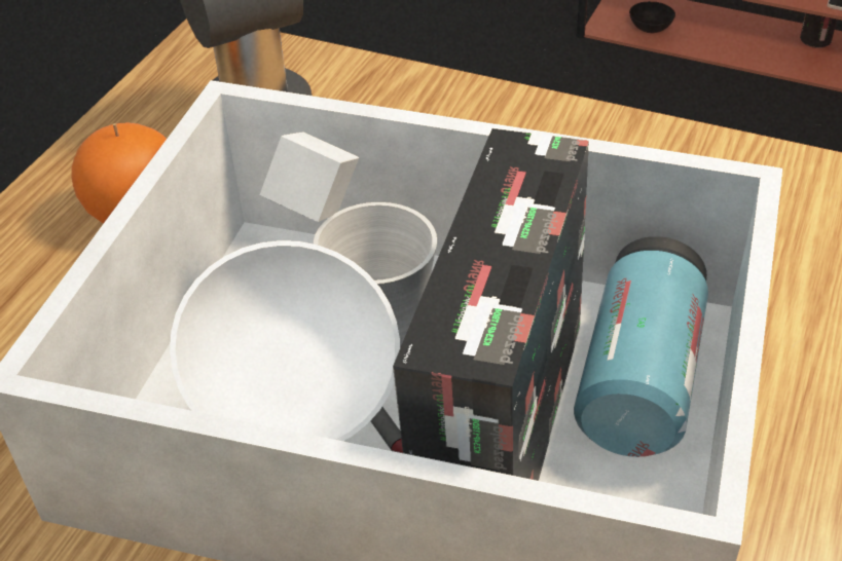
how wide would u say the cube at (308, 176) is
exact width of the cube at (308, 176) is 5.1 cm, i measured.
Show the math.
True span = 5.1 cm, as given
There's nothing to calculate: the width is 5.1 cm.
